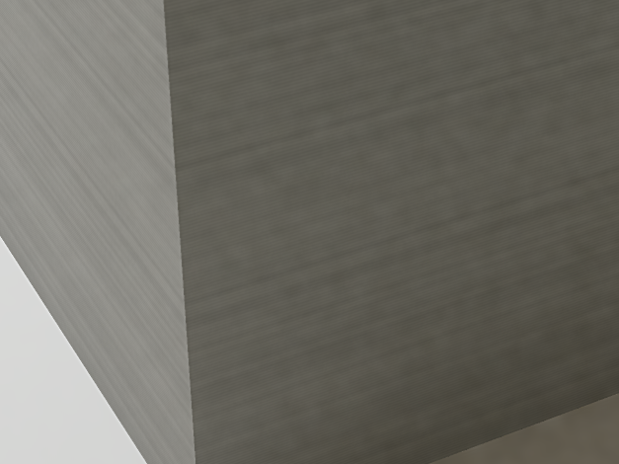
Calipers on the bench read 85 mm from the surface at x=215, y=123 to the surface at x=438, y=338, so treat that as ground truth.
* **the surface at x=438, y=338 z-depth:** 387 mm
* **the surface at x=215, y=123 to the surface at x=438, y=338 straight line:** 85 mm
